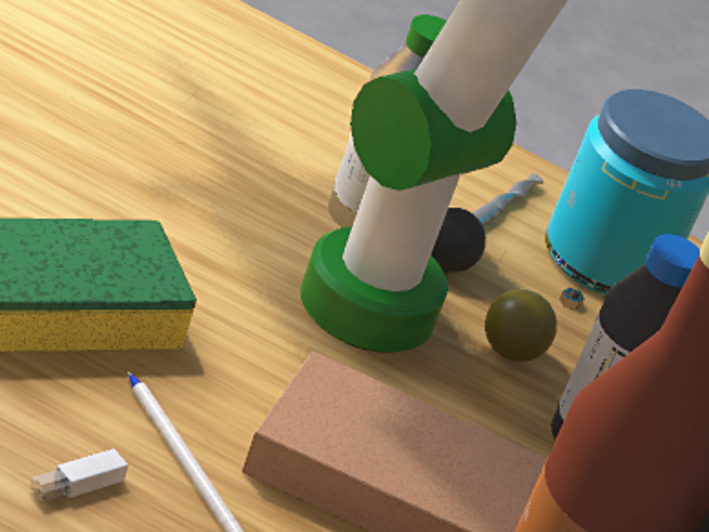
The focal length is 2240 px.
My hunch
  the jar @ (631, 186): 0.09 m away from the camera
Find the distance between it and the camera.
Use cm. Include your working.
True size: about 13.0 cm
Edges: (592, 290), (674, 99)
Size in the image = sqrt((674 - 592)^2 + (290 - 99)^2) = 208 px
Depth = focal length * true size / size in the image = 2240 * 13.0 / 208 = 140.0 cm
